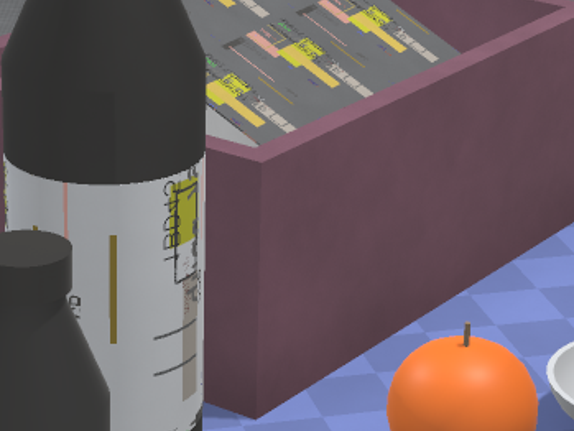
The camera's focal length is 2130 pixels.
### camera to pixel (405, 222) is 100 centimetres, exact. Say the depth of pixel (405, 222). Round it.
100 centimetres

